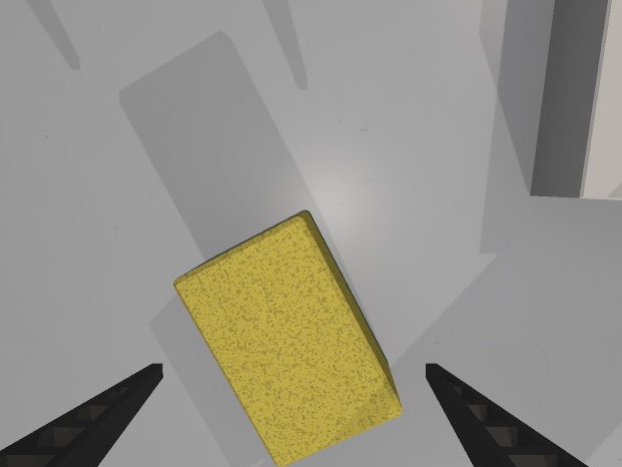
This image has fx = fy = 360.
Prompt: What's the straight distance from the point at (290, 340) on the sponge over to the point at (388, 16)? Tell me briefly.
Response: Somewhere around 14.6 centimeters.

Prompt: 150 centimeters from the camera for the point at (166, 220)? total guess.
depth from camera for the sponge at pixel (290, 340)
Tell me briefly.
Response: 14.1 centimeters, roughly.

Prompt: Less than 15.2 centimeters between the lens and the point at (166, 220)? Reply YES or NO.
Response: NO

